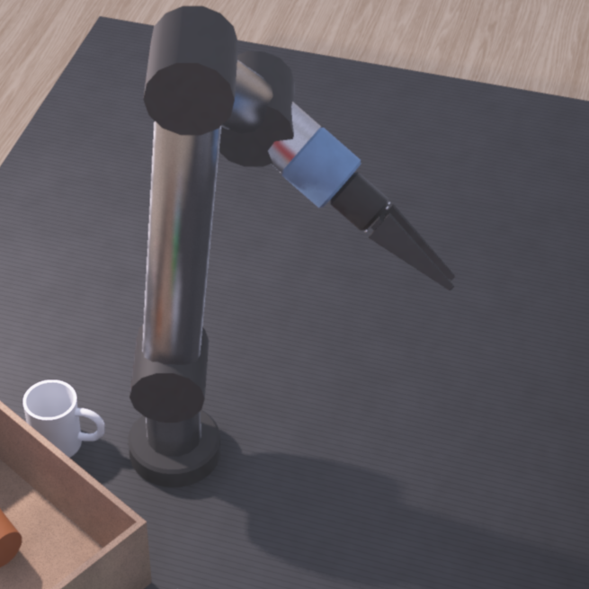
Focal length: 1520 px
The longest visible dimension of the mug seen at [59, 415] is 0.1 meters.
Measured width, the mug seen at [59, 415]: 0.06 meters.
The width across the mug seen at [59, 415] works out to 0.06 meters.
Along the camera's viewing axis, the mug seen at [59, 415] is 1.89 meters out.
